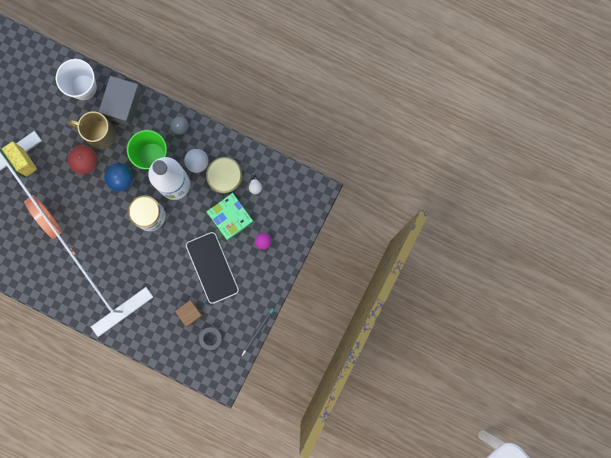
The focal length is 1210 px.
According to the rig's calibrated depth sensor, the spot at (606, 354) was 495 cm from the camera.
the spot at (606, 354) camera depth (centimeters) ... 495
